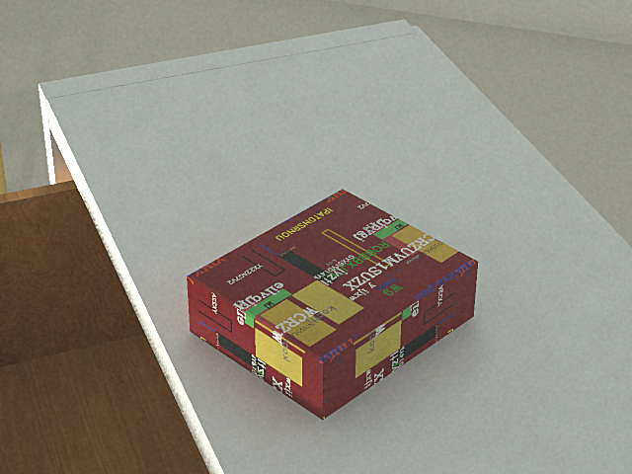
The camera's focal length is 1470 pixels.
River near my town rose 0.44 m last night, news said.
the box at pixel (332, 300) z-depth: 0.54 m
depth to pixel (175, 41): 4.06 m
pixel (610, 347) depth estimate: 0.56 m
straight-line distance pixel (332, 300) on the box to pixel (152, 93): 0.22 m
